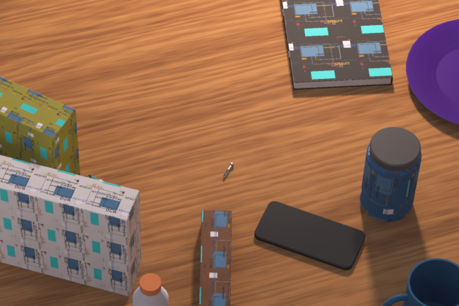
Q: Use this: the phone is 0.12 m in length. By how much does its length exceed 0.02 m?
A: 0.1 m.
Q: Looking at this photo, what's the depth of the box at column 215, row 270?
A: 1.93 m.
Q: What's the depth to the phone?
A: 1.98 m.
